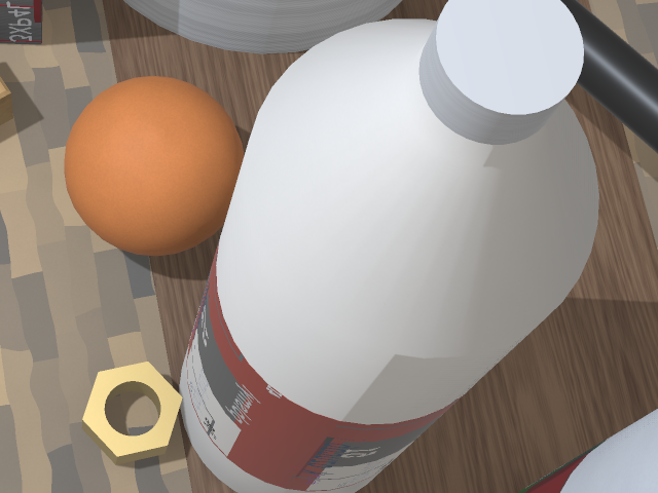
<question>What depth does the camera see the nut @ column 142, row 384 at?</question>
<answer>It's roughly 58 centimeters from the lens.</answer>
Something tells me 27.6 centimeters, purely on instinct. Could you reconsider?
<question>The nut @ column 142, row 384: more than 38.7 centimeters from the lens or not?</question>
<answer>yep</answer>
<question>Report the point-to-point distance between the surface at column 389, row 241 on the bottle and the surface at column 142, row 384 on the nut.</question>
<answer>roughly 25.1 centimeters</answer>
